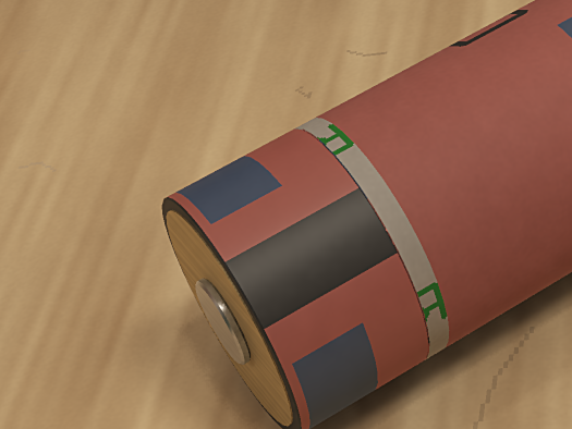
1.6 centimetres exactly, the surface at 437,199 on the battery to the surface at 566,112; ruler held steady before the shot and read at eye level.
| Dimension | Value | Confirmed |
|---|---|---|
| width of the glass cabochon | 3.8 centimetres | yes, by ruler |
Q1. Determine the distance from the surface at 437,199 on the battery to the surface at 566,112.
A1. 1.6 centimetres

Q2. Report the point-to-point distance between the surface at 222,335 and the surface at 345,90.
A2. about 5.8 centimetres

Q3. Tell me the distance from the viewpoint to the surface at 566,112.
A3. about 16.9 centimetres

